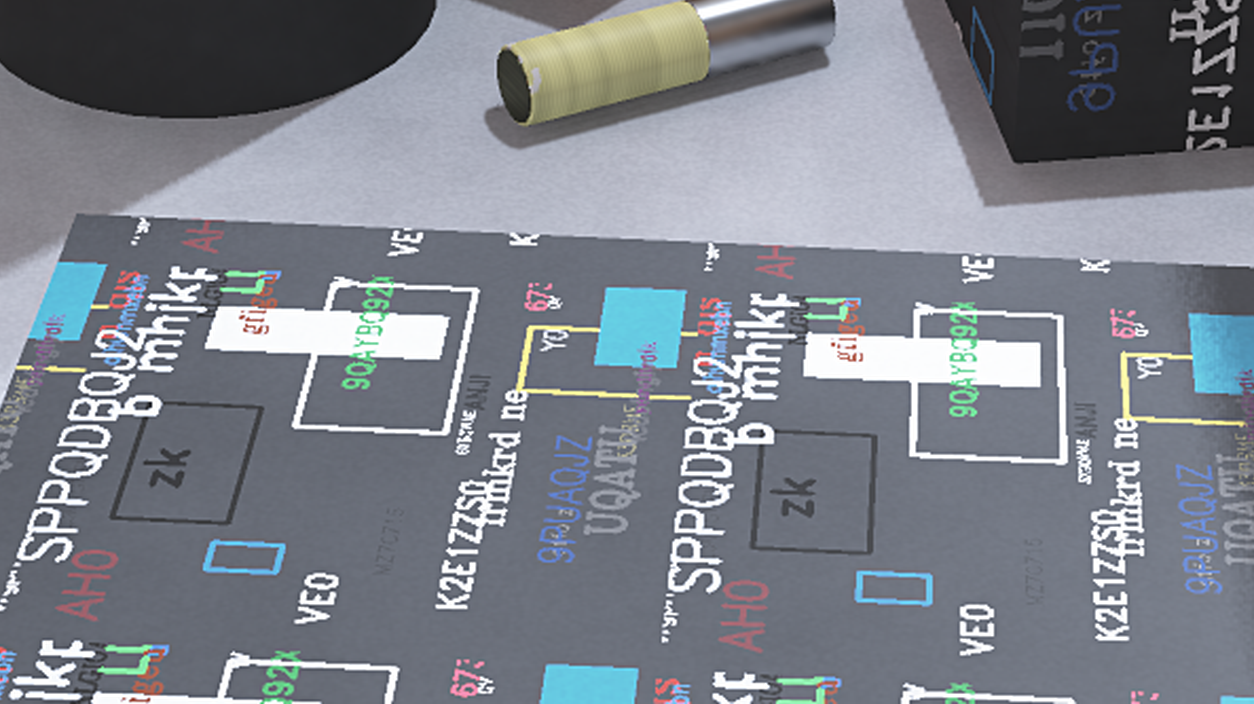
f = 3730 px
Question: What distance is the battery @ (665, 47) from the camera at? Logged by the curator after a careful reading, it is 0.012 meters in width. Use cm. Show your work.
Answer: True span = 1.2 cm (given)
Edges: (656, 7), (677, 85)
Span in the image = sqrt((677 - 656)^2 + (85 - 7)^2) = 81 px
Distance from the camera = focal length * true span / span in the image = 3730 * 1.2 / 81 = 55.3 cm
